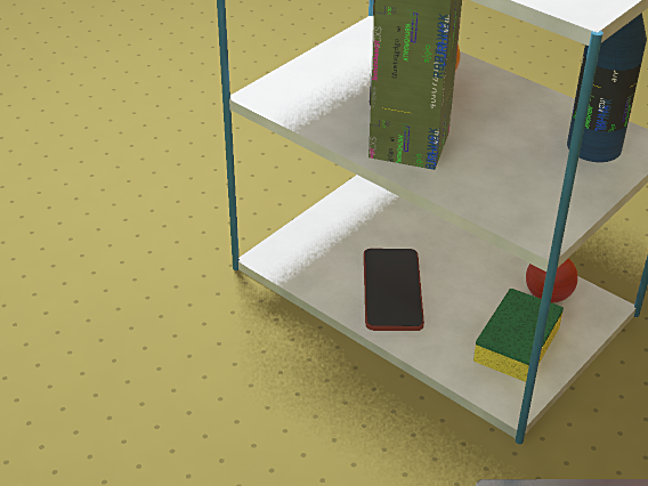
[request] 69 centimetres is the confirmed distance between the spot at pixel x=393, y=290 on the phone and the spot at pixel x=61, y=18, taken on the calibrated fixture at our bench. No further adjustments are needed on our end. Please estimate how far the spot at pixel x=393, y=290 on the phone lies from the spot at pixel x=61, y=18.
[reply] 69 centimetres
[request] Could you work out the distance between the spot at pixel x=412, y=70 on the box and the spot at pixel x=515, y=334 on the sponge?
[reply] ~27.1 centimetres
